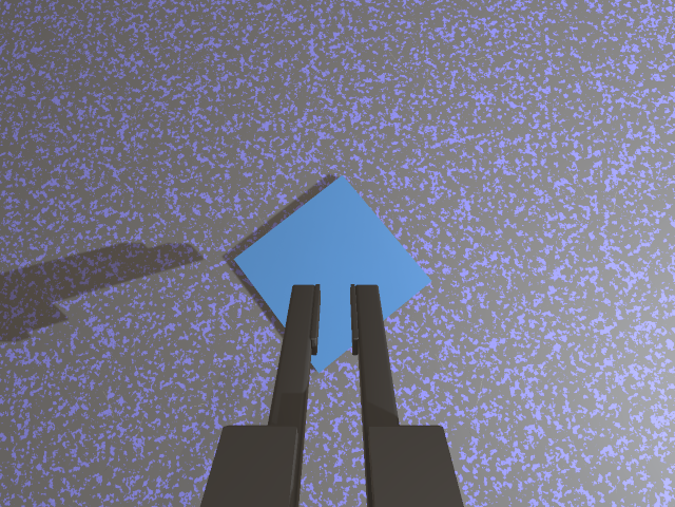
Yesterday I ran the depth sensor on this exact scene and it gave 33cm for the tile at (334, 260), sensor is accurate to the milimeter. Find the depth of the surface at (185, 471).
The distance between the lens and the surface at (185, 471) is 31.5cm.
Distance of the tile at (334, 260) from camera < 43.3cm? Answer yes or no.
Yes
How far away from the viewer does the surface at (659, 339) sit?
Relative to the camera, the surface at (659, 339) sits at a depth of 31.5cm.
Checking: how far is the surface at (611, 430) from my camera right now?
The scene depth at the surface at (611, 430) is 30.5cm.
